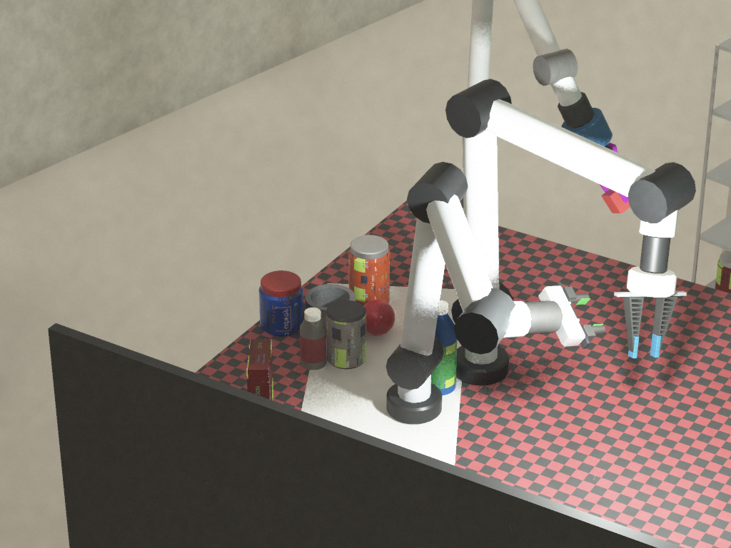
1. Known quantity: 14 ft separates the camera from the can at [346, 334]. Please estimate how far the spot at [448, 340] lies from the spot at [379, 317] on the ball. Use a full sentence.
A straight line from the spot at [379, 317] on the ball to the spot at [448, 340] would be 0.9 ft long.
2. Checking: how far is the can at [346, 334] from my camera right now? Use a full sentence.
Relative to the camera, the can at [346, 334] sits at a depth of 14 ft.
